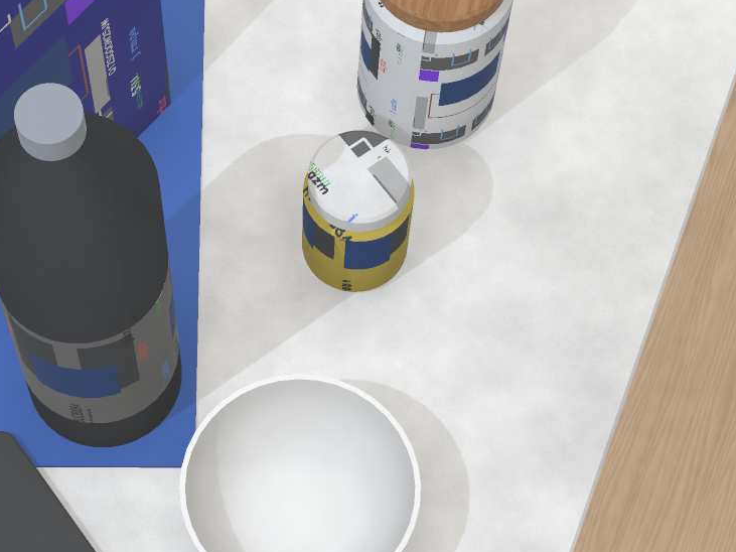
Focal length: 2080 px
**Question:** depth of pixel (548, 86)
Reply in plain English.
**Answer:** In camera coordinates, pixel (548, 86) has a depth of 126.6 centimeters.

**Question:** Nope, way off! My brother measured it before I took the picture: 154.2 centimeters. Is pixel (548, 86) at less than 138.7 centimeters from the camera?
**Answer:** no

